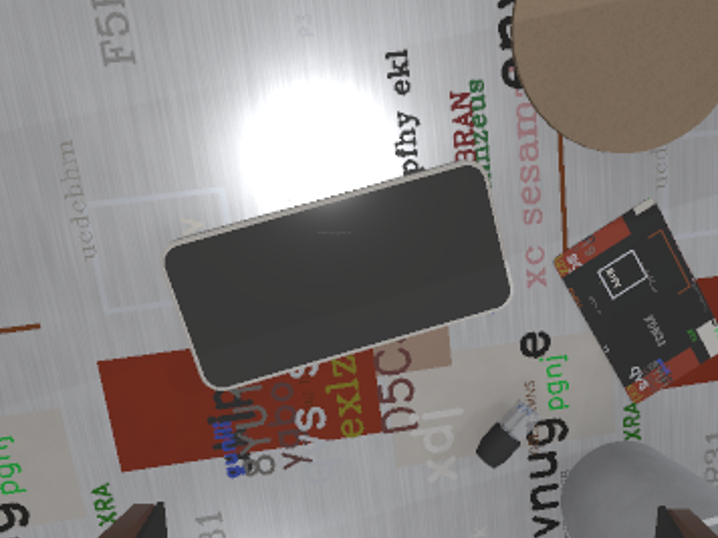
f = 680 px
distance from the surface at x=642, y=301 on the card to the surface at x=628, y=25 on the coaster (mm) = 123
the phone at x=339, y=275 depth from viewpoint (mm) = 292
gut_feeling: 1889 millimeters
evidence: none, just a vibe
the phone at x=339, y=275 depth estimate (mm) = 292
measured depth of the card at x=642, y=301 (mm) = 311
